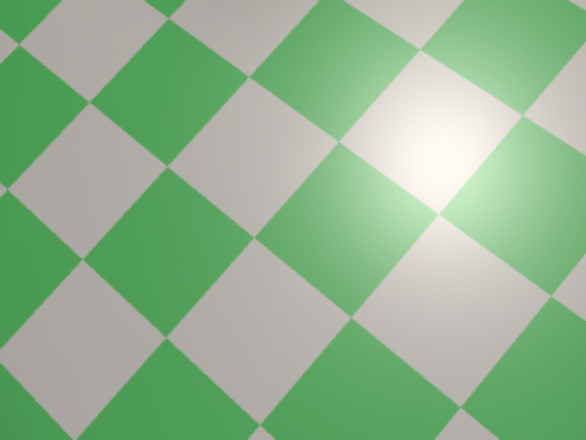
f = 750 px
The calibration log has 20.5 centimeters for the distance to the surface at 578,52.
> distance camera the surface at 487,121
Roughly 20.4 centimeters
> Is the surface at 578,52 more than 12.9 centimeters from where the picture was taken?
Yep
